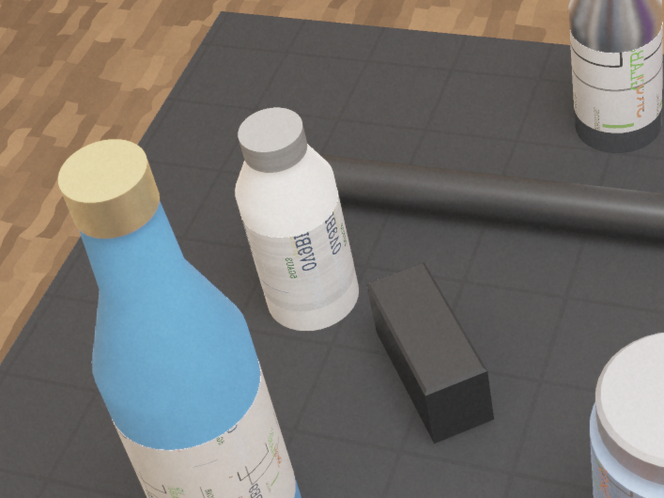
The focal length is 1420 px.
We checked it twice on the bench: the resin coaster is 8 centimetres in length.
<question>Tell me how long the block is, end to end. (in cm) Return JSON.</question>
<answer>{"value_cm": 8.2}</answer>
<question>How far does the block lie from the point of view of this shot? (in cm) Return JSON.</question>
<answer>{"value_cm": 64.2}</answer>
